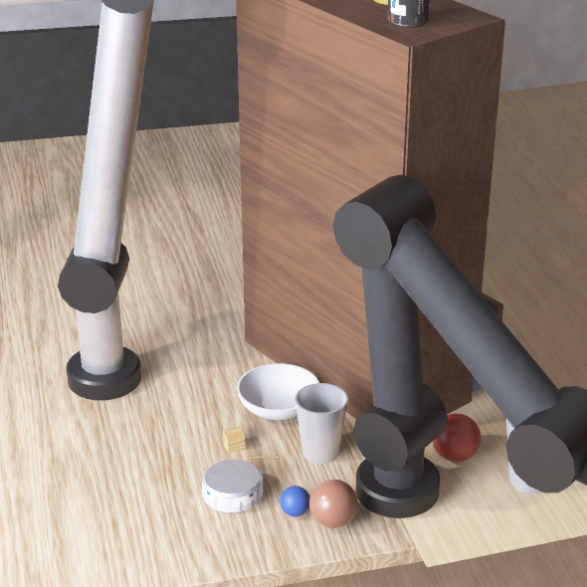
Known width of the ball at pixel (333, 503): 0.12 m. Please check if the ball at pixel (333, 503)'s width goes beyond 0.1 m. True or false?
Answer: true
